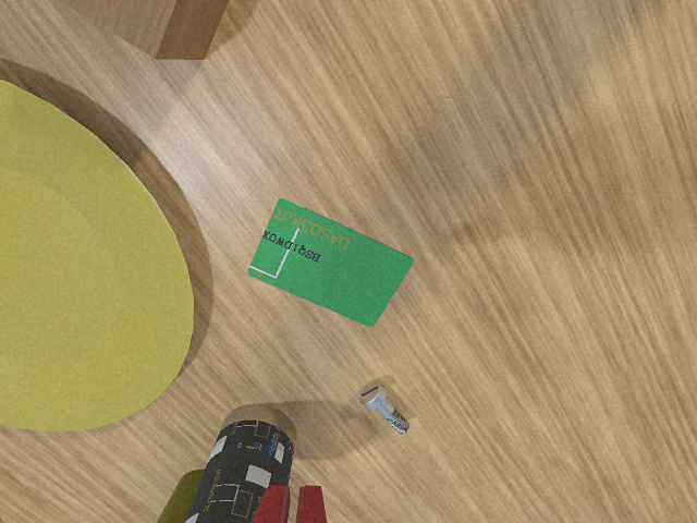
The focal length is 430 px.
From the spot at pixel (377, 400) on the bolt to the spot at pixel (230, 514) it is 10 cm.
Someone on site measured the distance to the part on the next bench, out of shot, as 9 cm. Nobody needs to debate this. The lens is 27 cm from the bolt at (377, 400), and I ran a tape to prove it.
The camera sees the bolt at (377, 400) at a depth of 27 cm.
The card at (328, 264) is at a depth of 25 cm.
